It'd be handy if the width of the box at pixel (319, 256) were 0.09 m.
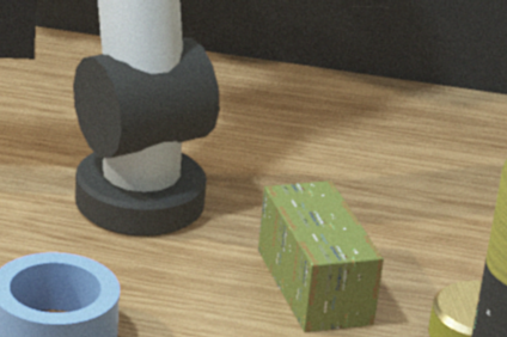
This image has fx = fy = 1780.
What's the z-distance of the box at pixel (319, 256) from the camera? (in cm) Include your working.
Real span ~ 9.3 cm
Edges: (275, 280), (364, 230)
Span in pixels = sqrt((364 - 275)**2 + (280 - 230)**2) = 102 px
Depth = focal length * real span / span in pixels = 1780 * 9.3 / 102 = 162.3 cm
